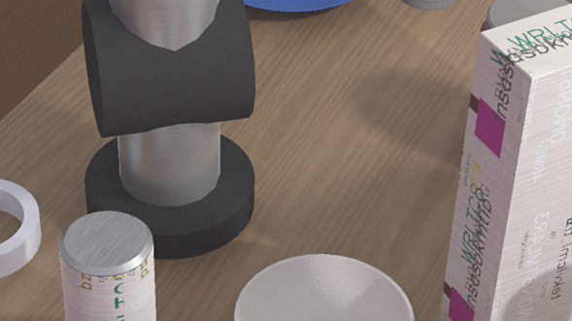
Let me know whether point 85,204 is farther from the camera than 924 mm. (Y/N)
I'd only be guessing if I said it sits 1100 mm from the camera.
Y
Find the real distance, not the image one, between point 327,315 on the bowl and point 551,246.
191 mm
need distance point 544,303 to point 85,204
397 mm
